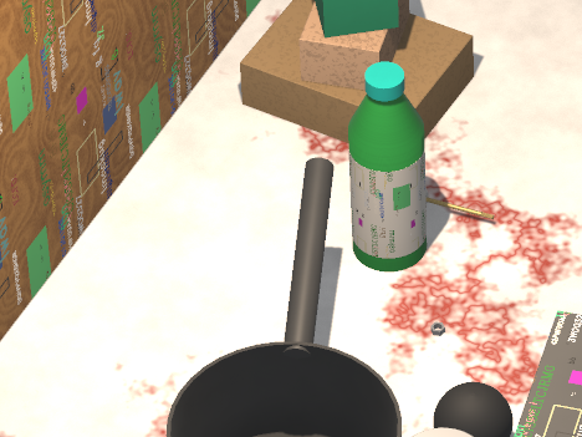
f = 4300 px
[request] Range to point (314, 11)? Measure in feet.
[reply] 11.2
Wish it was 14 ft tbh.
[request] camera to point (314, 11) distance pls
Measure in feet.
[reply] 11.2
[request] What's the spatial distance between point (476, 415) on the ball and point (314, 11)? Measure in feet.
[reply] 1.4
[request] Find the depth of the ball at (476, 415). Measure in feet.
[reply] 10.3
